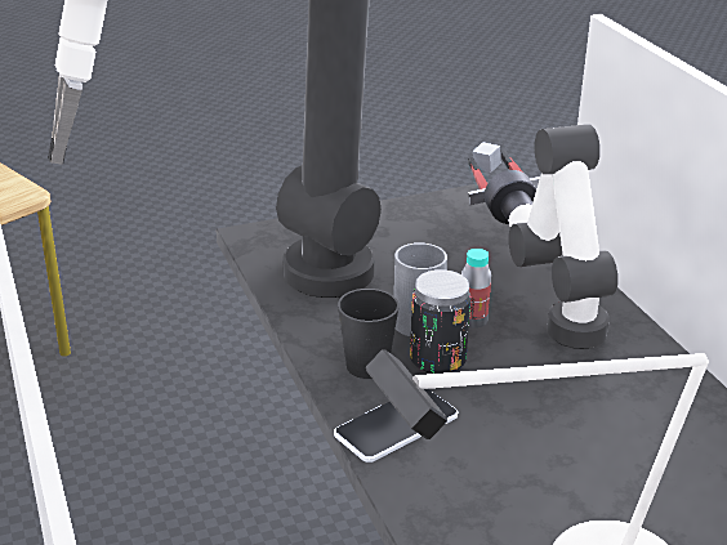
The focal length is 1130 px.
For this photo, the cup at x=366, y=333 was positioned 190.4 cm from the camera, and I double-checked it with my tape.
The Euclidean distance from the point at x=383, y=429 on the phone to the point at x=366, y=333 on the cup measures 17 cm.
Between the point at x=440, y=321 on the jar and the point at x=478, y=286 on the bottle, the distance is 17.5 cm.
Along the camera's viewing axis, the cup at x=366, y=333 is 190.4 cm out.
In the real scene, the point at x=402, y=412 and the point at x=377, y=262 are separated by 112 cm, point to point.
